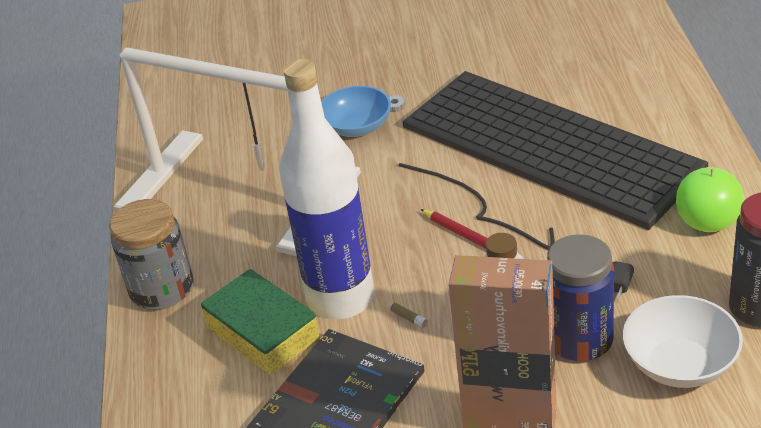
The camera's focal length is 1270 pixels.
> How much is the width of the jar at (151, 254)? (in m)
0.07m
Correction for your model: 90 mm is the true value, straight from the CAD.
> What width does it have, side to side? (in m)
0.09m
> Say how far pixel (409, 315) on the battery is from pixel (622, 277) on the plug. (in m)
0.28m
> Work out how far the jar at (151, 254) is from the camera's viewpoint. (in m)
1.67m
